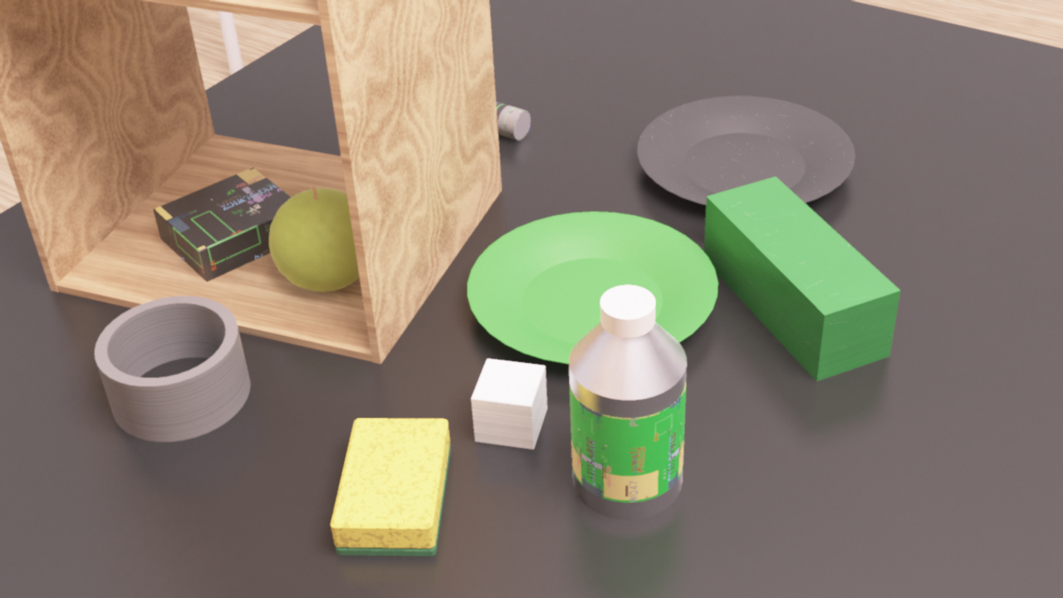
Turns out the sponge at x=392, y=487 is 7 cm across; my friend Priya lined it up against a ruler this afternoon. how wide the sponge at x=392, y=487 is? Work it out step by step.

Real span ~ 7.0 cm (from the question)
There's nothing to calculate: the width is 7.0 cm.
